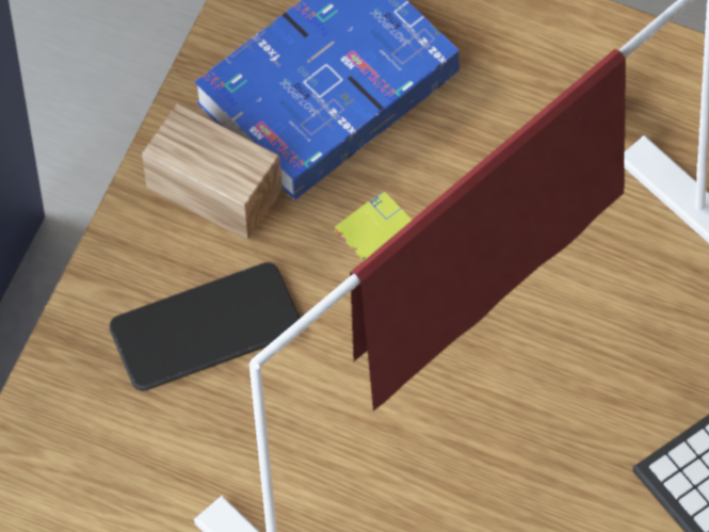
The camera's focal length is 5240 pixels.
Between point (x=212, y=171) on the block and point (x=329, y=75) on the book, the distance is 0.14 m.
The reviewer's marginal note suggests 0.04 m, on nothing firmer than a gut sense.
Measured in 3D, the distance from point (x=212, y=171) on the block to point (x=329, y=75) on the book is 0.14 m.
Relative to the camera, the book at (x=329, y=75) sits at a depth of 4.34 m.
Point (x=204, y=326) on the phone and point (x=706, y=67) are 0.48 m apart.
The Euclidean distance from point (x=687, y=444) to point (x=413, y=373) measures 0.27 m.
